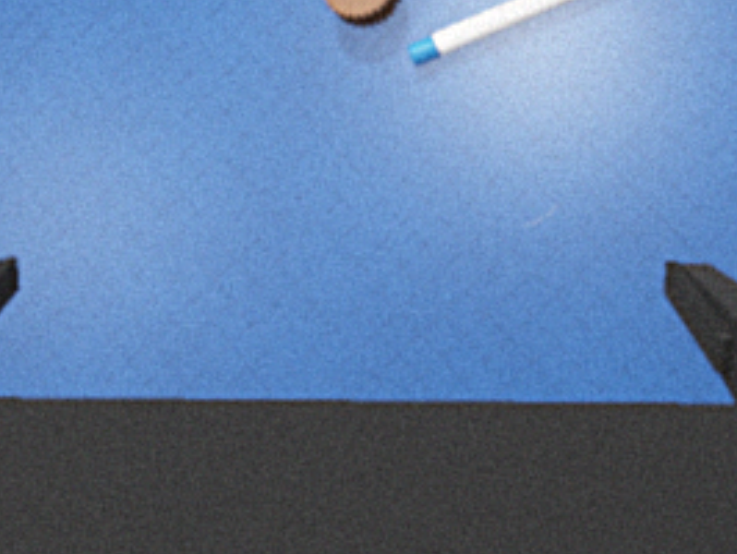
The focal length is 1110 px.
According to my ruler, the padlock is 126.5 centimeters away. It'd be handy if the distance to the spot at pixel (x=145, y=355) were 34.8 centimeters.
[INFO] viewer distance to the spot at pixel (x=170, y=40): 44.2 centimeters
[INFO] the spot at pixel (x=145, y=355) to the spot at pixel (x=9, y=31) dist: 15 centimeters
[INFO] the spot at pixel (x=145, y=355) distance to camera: 44 centimeters
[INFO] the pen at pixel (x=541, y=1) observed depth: 40.2 centimeters
